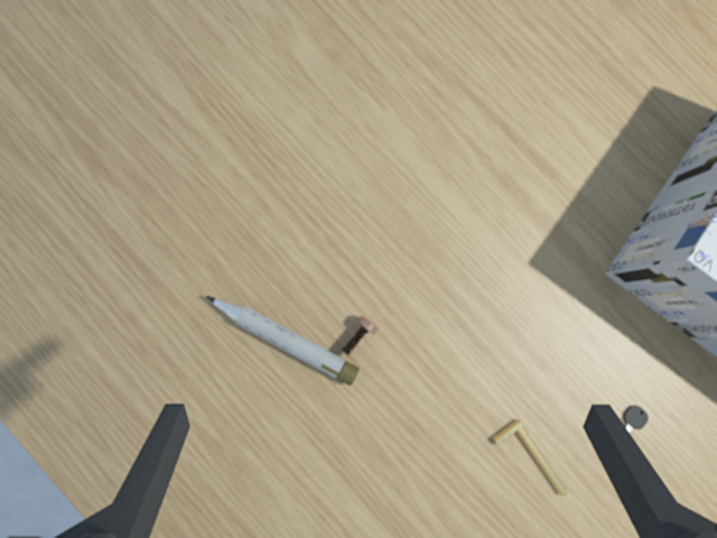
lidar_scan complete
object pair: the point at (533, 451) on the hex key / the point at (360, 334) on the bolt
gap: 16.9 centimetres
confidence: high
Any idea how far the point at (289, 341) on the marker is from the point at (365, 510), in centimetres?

14.8 centimetres

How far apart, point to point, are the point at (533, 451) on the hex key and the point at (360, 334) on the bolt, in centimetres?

The answer is 16.9 centimetres.

